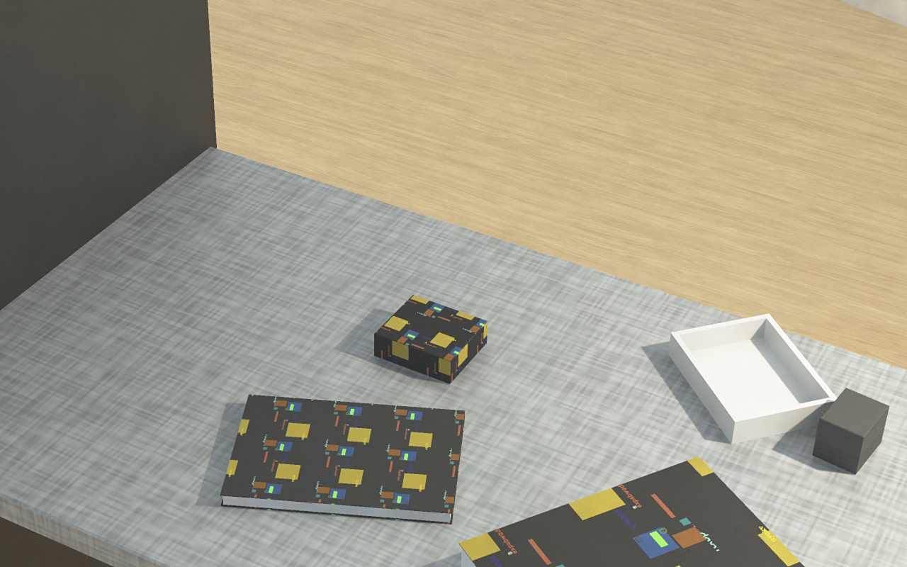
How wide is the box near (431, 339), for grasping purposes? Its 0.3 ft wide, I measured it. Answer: 0.3 ft
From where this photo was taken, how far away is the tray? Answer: about 5.4 ft
